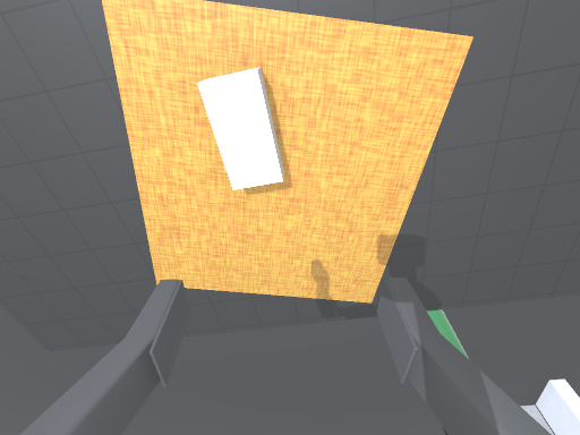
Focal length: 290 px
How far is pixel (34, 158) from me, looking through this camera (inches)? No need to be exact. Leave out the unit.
12
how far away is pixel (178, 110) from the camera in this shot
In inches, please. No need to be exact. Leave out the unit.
10
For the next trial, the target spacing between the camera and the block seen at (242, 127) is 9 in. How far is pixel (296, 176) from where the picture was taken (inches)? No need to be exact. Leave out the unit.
12
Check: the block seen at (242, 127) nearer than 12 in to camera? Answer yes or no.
Yes.
